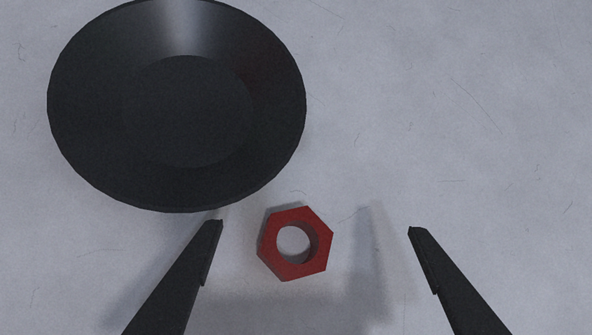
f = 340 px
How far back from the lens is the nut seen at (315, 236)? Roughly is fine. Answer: 8 inches or so.
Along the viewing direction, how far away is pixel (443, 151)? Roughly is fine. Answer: The depth is 10 inches.
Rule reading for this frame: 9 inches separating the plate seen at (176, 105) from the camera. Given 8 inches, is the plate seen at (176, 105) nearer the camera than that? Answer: no
